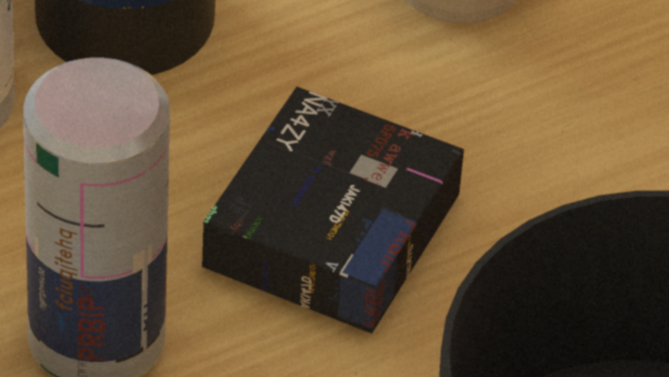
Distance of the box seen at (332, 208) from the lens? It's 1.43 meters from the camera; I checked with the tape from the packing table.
1.43 meters

